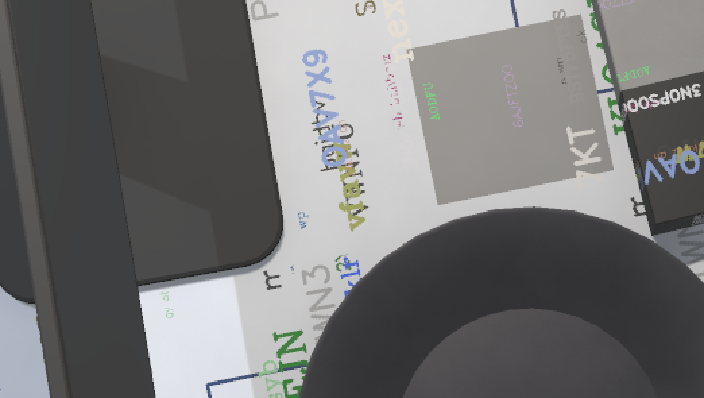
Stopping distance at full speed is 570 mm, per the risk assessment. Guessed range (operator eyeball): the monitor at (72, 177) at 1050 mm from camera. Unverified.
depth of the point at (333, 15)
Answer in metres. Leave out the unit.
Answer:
1.73
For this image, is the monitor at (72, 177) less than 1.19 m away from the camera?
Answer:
No
